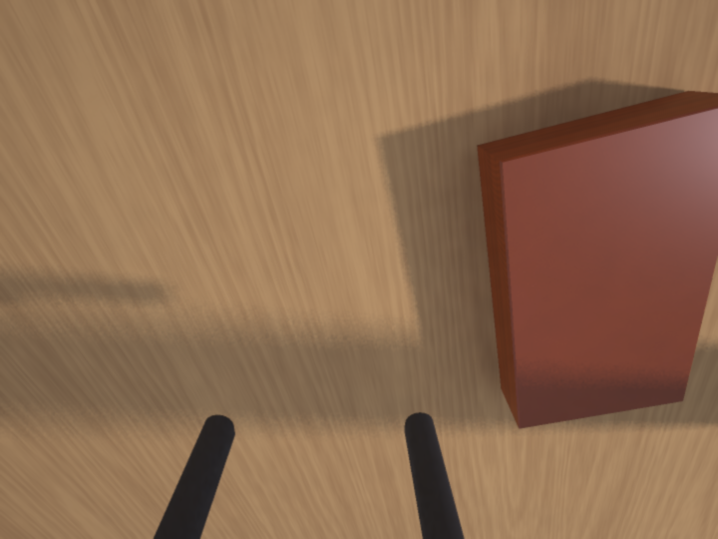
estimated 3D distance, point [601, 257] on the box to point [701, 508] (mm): 317
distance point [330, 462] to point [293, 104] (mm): 249
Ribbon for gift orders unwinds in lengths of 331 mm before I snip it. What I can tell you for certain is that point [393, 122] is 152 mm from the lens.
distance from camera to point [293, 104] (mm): 148
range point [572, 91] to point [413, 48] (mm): 66
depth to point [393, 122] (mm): 152
